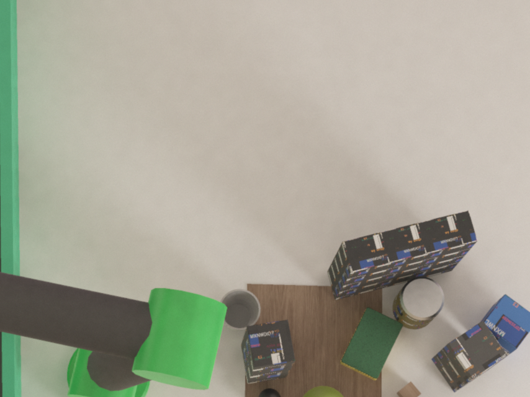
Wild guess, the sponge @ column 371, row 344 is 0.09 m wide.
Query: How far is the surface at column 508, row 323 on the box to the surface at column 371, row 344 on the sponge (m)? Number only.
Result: 0.24
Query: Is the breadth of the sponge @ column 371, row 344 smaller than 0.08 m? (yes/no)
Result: yes
